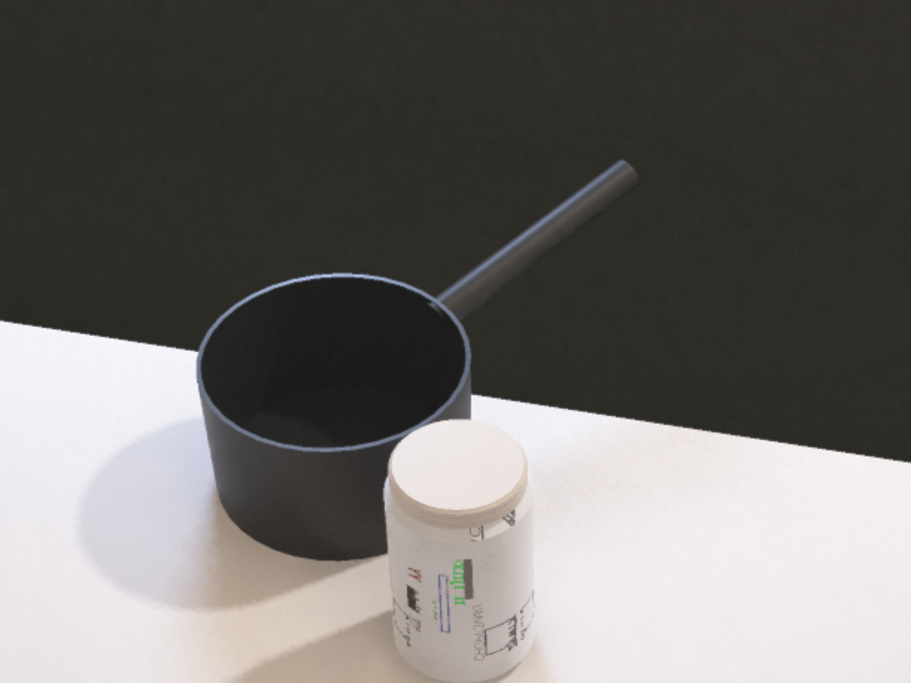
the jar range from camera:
46.9 in
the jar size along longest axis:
6.2 in
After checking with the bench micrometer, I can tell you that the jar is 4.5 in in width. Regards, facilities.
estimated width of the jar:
4.5 in
